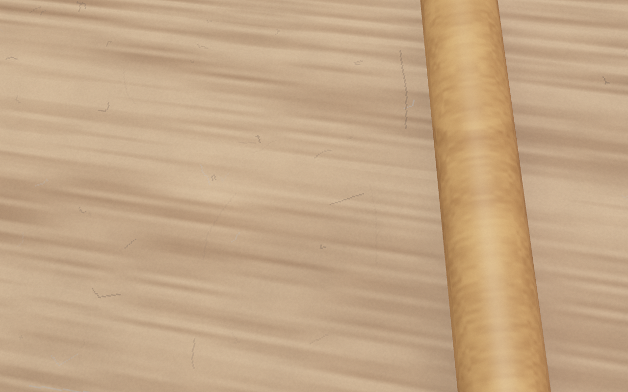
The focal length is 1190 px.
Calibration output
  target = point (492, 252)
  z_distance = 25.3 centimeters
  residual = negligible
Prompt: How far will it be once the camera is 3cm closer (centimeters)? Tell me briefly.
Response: It works out to 22.3cm.

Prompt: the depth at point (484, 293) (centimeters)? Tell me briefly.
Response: Depth: 24.9cm.

